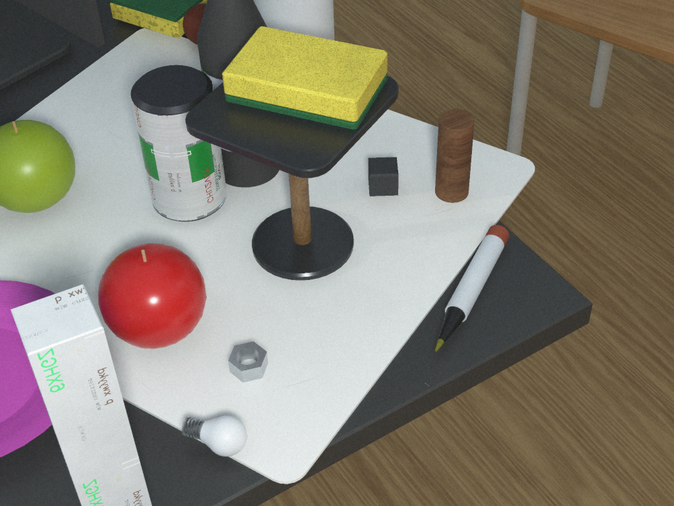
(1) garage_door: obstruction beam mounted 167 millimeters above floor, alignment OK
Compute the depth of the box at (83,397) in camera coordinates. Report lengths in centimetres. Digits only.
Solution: 59.9
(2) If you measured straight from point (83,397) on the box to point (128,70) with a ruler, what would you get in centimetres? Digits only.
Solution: 55
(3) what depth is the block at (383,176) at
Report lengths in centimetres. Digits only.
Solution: 90.9
